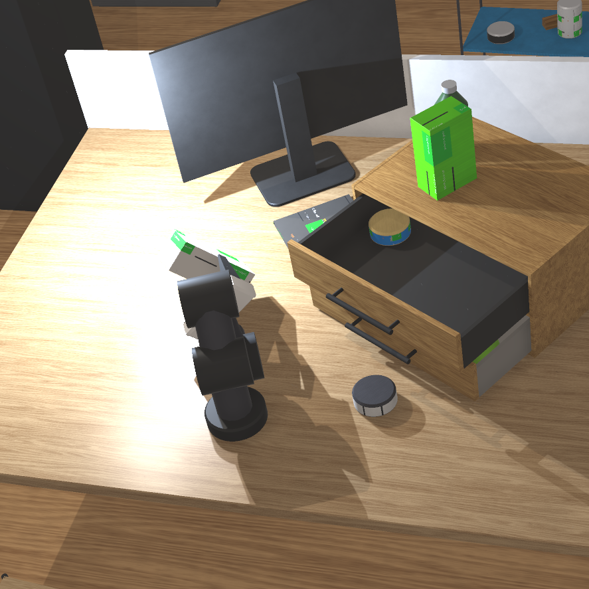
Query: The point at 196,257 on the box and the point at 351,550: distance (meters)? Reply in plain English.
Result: Going straight from the point at 196,257 on the box to the point at 351,550 covers 1.1 m.
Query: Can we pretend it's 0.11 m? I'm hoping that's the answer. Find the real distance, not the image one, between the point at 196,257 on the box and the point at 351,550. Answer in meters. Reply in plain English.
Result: Measured point to point, the point at 196,257 on the box and the point at 351,550 are 1.1 m apart.
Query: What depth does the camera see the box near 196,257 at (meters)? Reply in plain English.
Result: In camera coordinates, the box near 196,257 has a depth of 2.68 m.
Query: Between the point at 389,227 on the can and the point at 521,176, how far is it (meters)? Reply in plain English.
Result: Straight-line distance, the point at 389,227 on the can to the point at 521,176: 0.28 m.
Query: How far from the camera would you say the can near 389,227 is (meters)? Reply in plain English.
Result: The can near 389,227 has a depth from the camera of 2.7 m.
